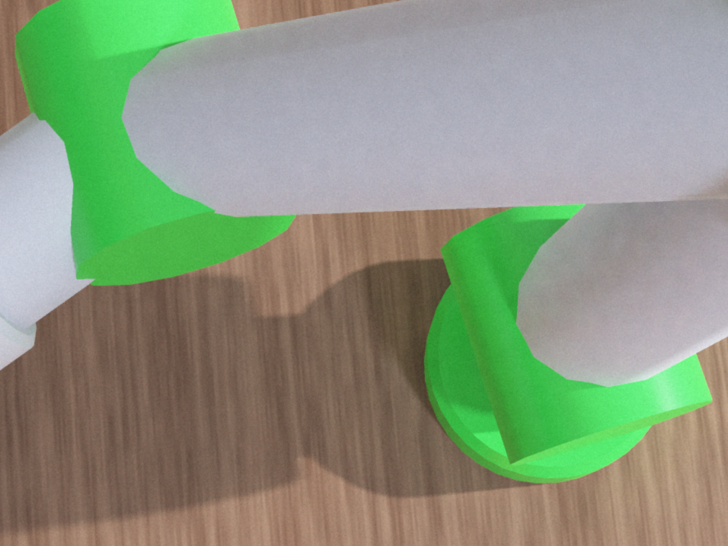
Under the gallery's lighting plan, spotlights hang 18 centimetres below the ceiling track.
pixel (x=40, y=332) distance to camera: 63 centimetres
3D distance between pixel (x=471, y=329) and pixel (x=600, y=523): 14 centimetres
